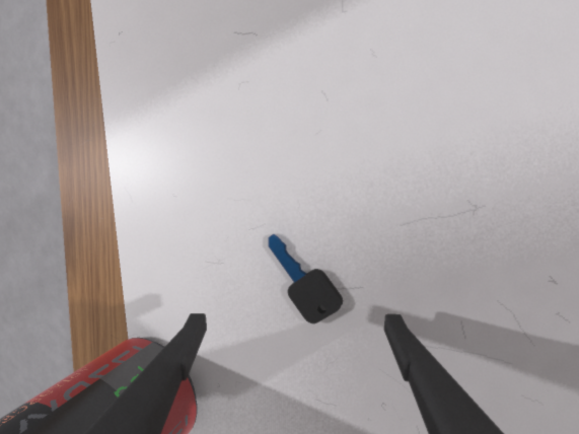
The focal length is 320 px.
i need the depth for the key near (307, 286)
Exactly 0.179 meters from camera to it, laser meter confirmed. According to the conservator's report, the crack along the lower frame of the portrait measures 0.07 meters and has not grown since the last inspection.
0.179 meters.
